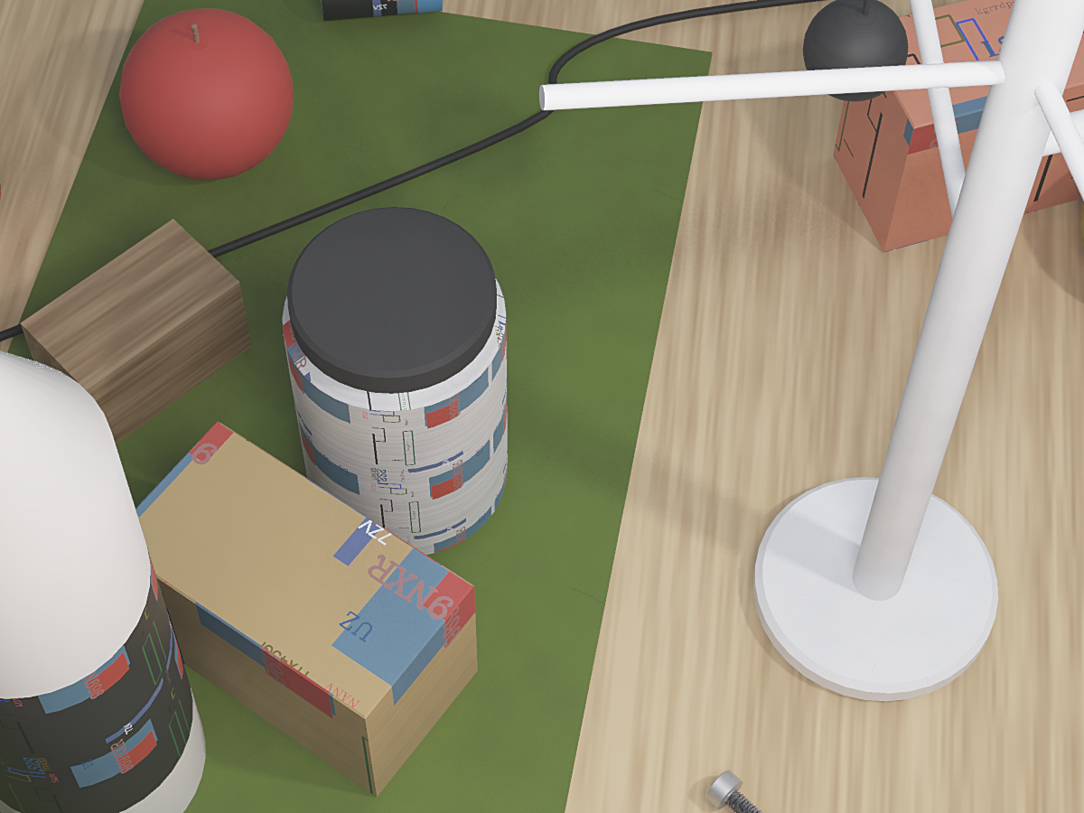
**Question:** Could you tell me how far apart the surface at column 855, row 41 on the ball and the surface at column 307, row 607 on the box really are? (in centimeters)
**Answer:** 29.9 cm.

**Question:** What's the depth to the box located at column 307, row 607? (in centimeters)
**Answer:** 82.7 cm.

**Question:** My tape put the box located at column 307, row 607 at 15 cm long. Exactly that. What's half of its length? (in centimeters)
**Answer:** 7.5 cm.

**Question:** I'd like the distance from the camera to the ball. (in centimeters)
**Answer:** 79.2 cm.

